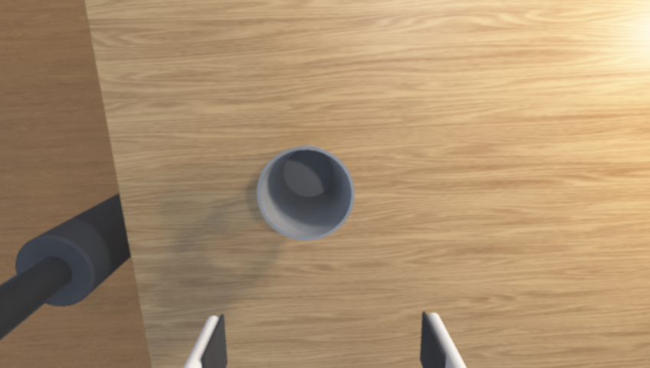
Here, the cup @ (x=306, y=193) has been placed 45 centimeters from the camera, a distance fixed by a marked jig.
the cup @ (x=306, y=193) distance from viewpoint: 45 centimeters
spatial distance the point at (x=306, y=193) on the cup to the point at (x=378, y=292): 16 centimeters
